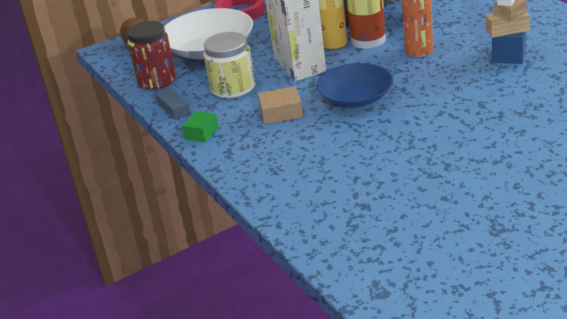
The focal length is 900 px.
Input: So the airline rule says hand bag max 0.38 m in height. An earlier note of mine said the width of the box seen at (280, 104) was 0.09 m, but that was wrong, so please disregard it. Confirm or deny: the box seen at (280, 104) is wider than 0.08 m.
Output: nope
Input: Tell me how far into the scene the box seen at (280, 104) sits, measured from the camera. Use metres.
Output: about 1.51 m
